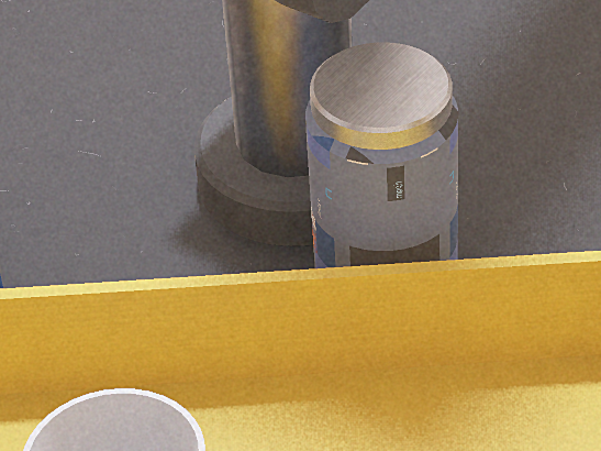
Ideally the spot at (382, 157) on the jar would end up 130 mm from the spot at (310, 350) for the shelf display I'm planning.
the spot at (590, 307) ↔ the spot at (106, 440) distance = 267 mm
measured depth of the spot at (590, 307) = 1066 mm
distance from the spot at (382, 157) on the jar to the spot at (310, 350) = 120 mm
